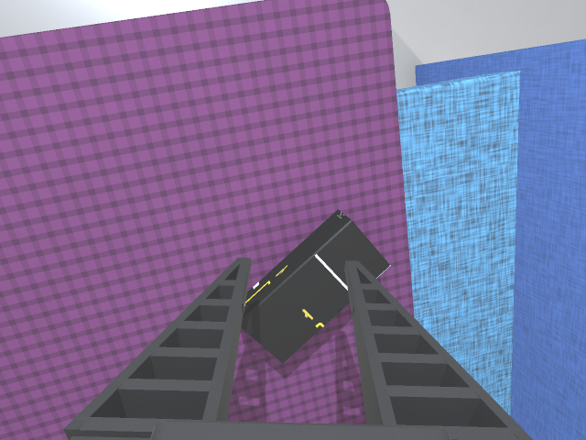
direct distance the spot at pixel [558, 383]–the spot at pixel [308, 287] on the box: 641 millimeters
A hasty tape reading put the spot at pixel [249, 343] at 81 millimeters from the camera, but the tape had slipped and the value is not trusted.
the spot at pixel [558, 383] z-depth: 640 millimeters
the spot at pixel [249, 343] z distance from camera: 239 millimeters
